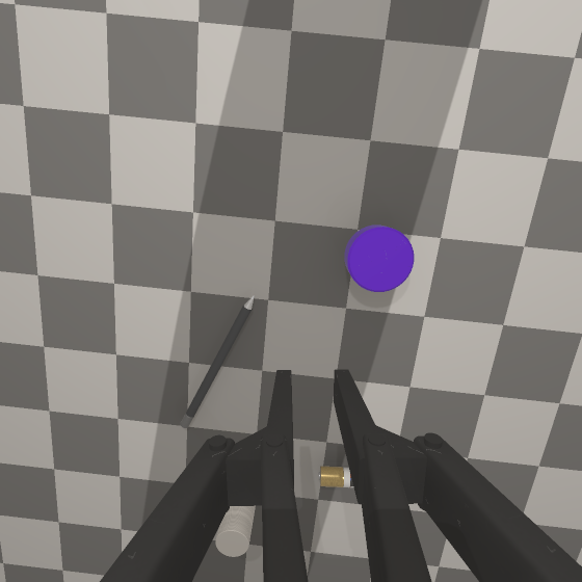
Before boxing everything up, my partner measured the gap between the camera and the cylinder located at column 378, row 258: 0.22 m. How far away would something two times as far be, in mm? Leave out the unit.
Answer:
440
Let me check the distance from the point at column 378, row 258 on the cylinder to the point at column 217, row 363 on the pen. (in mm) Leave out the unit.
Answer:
137
